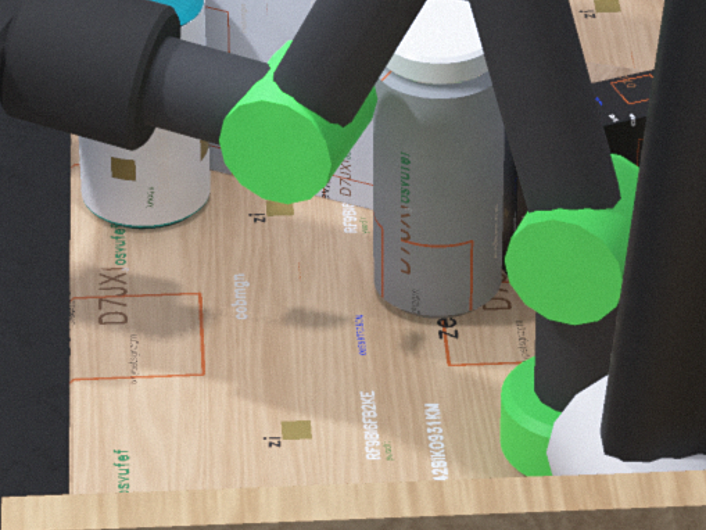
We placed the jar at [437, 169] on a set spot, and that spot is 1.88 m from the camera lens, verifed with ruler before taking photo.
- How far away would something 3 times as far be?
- 5.64 m.
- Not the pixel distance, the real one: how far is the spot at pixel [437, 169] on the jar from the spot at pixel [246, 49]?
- 0.16 m.
